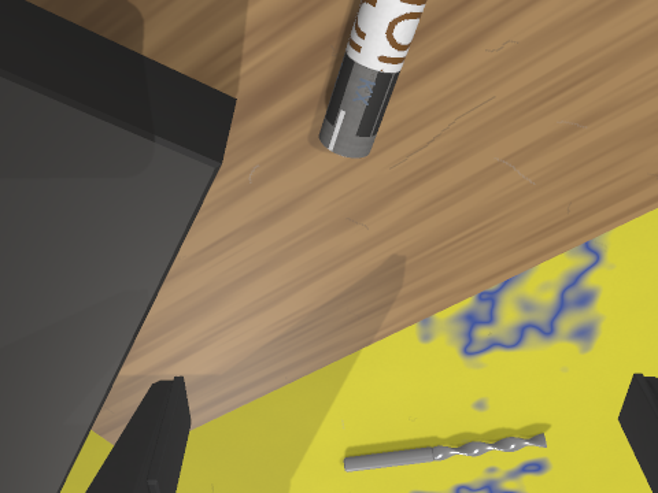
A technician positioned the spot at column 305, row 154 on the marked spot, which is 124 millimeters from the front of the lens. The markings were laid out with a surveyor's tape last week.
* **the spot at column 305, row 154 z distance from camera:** 124 millimeters.
